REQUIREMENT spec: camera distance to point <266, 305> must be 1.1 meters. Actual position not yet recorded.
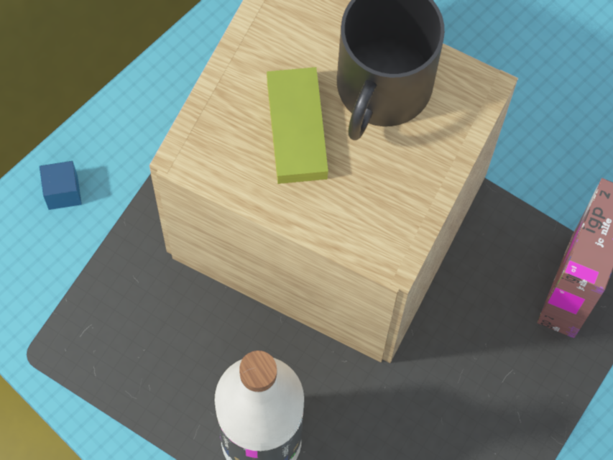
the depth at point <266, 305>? about 1.81 meters
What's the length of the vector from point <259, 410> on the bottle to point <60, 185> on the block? about 0.37 meters
